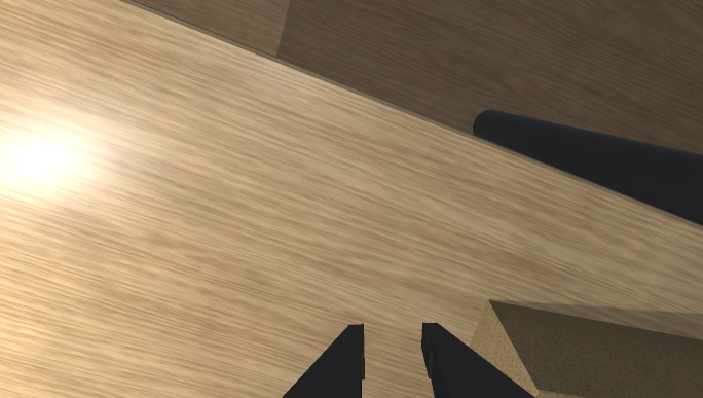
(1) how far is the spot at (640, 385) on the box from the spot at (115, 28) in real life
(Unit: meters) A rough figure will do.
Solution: Approximately 0.35 m.
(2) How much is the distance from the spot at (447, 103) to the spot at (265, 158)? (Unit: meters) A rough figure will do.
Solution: About 0.82 m apart.
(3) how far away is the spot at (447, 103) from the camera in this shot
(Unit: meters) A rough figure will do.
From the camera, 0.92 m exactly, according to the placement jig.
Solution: From what you told me, 0.92 m.
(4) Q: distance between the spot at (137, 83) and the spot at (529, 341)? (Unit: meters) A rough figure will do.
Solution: I get 0.27 m.
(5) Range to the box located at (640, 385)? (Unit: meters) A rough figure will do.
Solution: Depth: 0.17 m.
